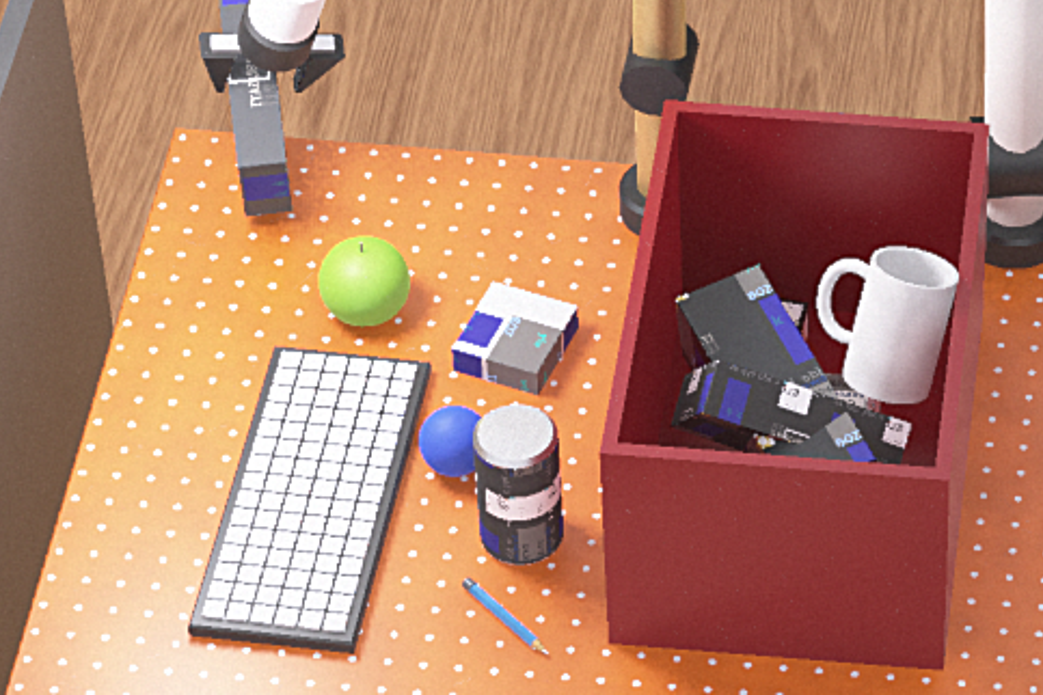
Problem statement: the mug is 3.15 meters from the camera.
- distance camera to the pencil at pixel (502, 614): 3.19 meters
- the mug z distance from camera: 3.15 meters
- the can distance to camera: 3.17 meters
